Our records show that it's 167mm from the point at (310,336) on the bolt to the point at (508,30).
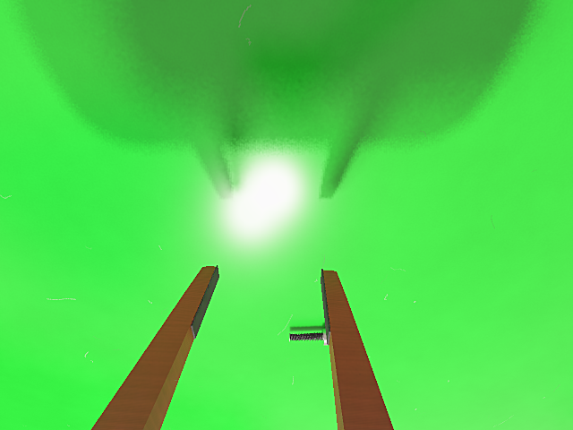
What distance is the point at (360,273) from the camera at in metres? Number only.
0.144
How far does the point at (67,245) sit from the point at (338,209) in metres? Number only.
0.138
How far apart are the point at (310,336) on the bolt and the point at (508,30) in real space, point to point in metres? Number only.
0.167
